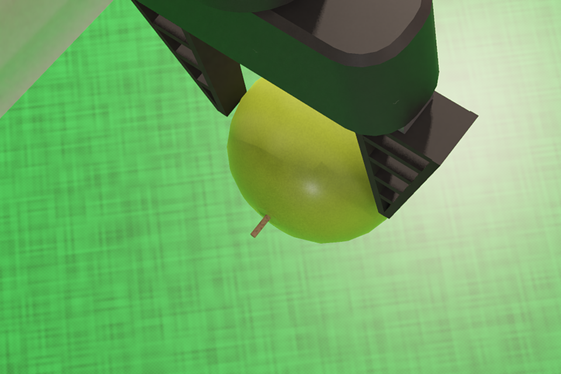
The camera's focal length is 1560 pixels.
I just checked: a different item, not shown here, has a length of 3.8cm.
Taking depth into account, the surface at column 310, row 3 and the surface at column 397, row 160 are 8cm apart.
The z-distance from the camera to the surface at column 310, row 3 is 47cm.
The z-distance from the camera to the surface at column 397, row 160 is 53cm.
